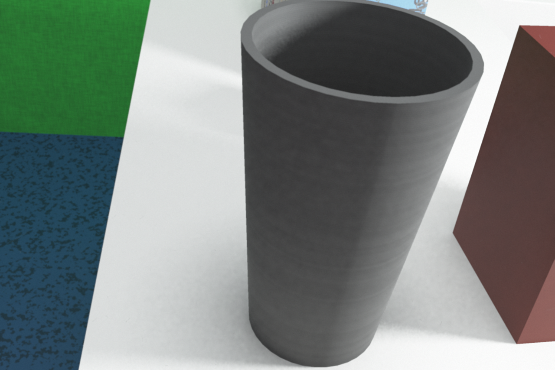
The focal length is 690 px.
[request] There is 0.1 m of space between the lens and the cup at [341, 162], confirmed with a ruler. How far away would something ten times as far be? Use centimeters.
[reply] That would be 100 centimeters.
